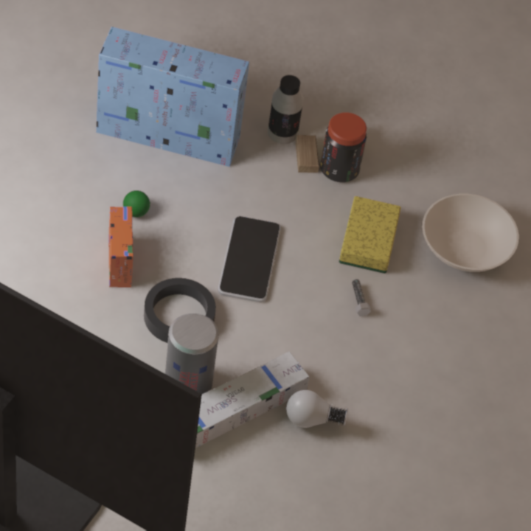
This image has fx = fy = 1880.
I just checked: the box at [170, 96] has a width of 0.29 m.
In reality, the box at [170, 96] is 0.29 m wide.
